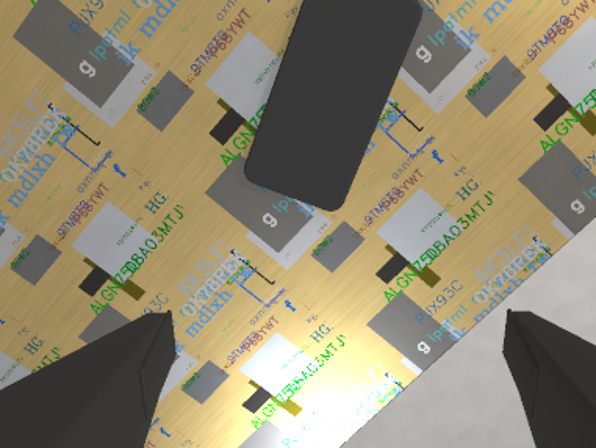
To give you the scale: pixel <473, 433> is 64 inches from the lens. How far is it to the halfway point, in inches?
32 inches.
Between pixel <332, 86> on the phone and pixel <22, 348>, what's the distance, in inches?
12 inches.
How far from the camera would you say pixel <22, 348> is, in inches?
19.6 inches.
